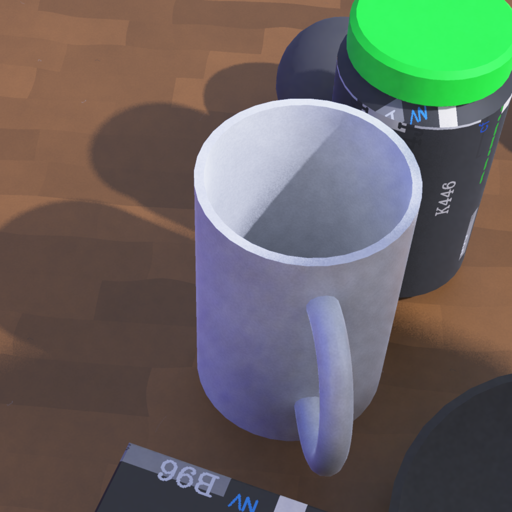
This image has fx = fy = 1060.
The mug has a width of 6.7 cm.
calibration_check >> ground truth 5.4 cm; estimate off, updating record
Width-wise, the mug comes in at 5.4 cm.
